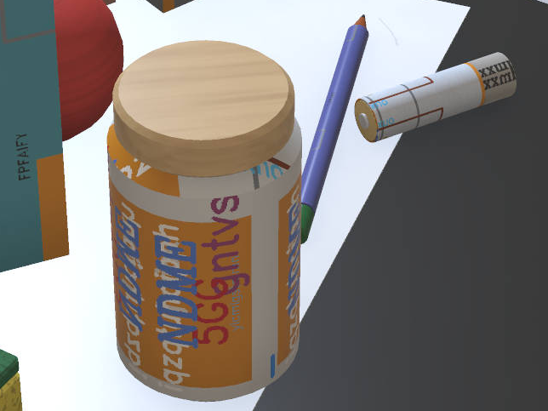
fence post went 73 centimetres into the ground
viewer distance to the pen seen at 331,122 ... 94.7 centimetres
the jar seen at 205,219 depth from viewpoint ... 77.7 centimetres
